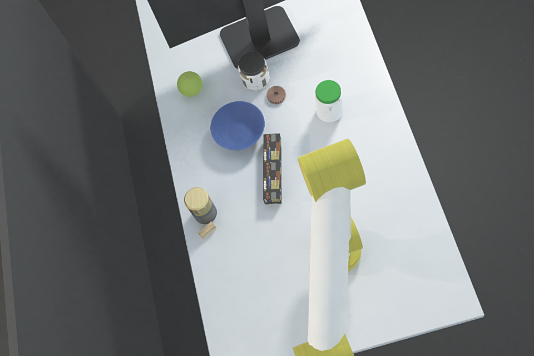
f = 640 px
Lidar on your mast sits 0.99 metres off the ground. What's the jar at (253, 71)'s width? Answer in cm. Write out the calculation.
Depth ≈ 186.8 cm
Endpoints: (240, 74), (267, 67)
Size in the image = √((267 - 240)² + (74 - 67)²) = 28 px
True size = depth × size in the image / focal length = 186.8 × 28 / 640 = 8.2 cm
